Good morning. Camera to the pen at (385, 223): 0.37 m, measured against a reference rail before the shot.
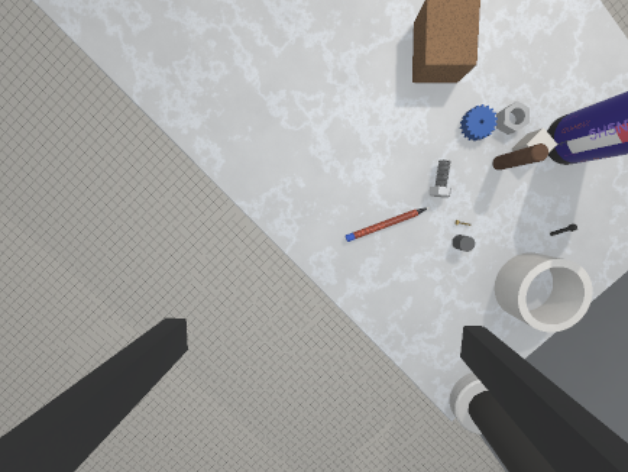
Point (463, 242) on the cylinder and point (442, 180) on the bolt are 0.088 m apart.
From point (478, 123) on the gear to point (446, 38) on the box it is 0.107 m.
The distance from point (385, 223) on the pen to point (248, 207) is 0.189 m.
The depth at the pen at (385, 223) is 0.37 m.
